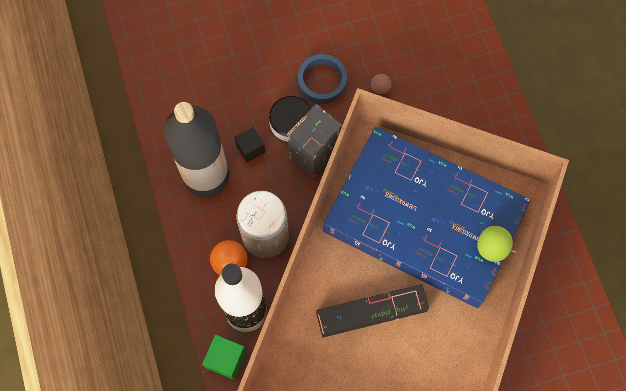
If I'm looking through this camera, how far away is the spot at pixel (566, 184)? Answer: About 264 centimetres
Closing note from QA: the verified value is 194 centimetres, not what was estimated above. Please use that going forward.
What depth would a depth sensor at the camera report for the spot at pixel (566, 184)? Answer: 194 centimetres
